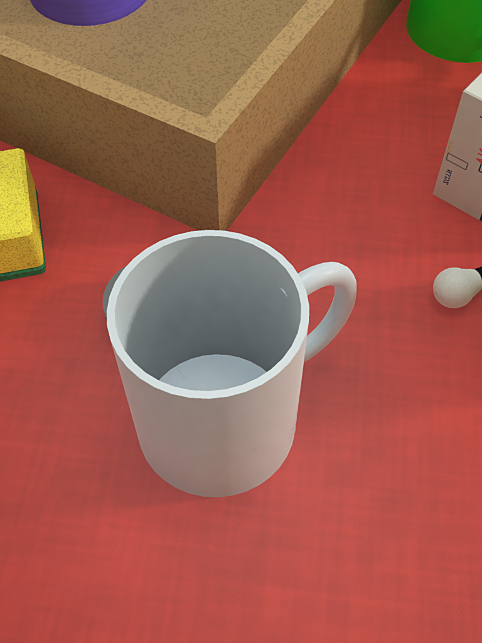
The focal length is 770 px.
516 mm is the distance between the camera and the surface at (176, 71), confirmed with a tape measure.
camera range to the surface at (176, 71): 516 mm.
